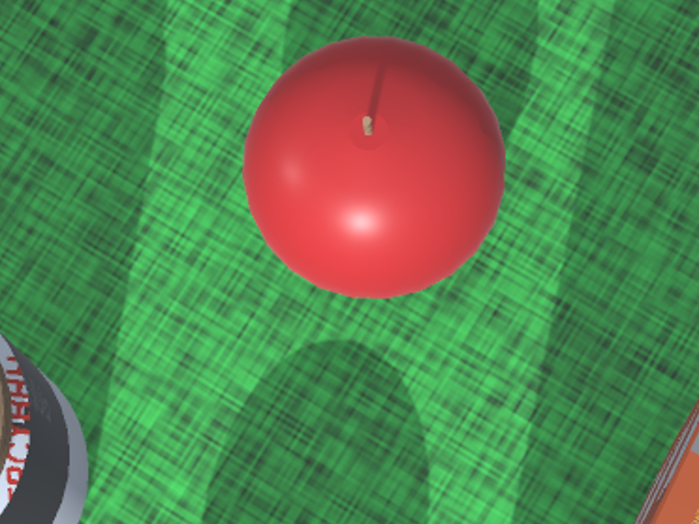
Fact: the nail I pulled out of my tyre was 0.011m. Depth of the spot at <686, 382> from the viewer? About 0.642m
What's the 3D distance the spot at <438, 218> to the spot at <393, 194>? About 0.016m
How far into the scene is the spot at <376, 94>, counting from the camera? About 0.595m
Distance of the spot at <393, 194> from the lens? About 0.59m
